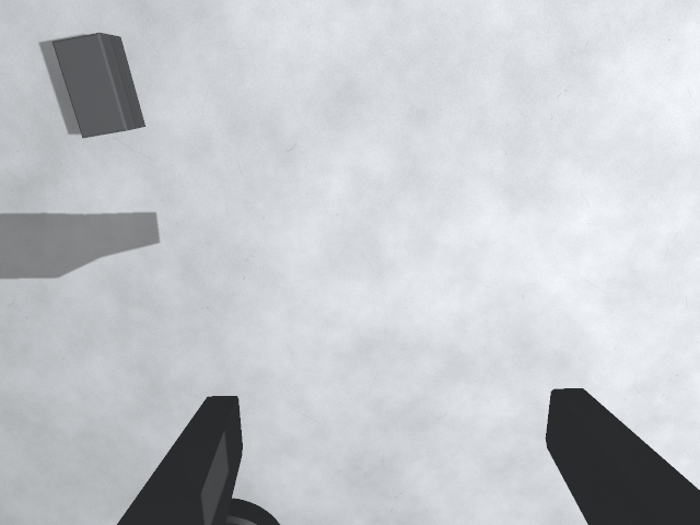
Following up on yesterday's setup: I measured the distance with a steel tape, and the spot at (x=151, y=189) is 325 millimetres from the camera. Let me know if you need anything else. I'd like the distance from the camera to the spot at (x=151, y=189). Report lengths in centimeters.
That's 32.5 centimetres.
